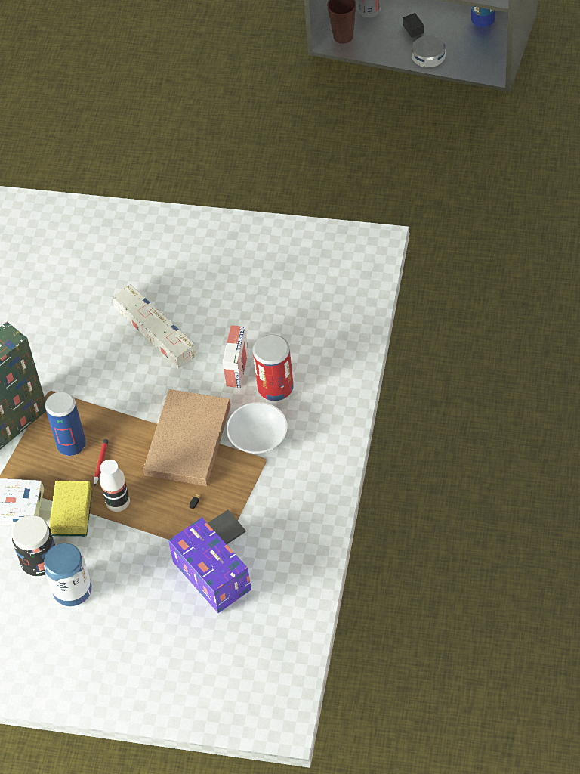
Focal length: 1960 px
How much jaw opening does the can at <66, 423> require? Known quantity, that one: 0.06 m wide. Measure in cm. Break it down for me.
True size ≈ 6.0 cm, as given
No estimate is needed, so the answer is 6.0 cm.
